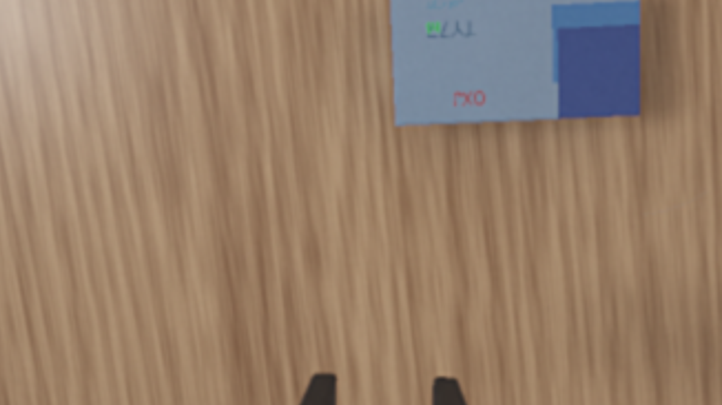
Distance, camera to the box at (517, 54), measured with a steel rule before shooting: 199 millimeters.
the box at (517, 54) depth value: 199 millimeters
